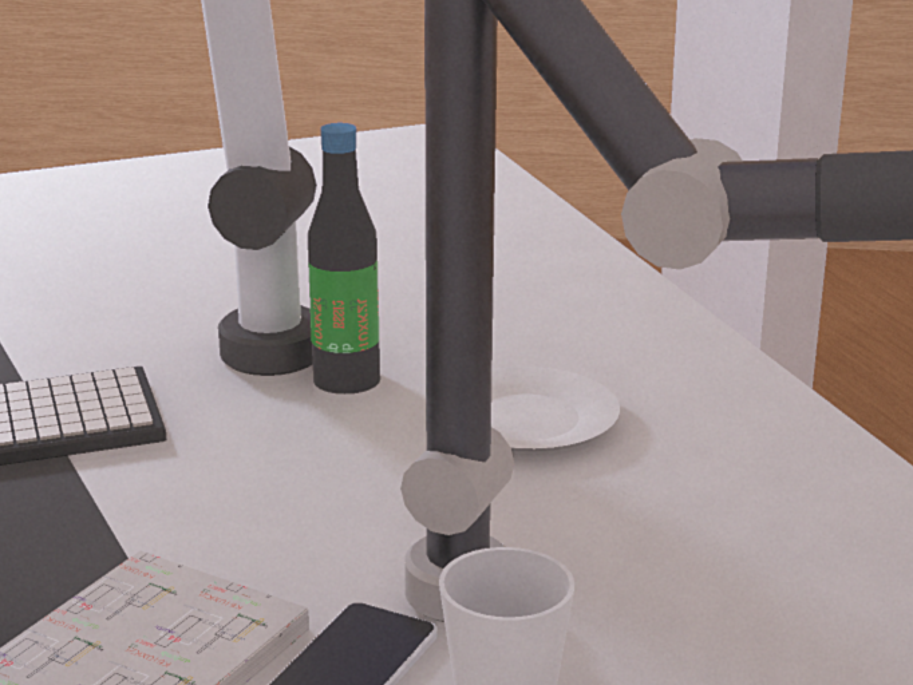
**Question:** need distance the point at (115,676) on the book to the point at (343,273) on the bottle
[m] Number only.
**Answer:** 0.47

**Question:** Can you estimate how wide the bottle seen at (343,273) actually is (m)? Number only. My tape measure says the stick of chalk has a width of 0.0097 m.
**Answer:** 0.058

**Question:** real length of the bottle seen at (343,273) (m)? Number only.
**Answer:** 0.236

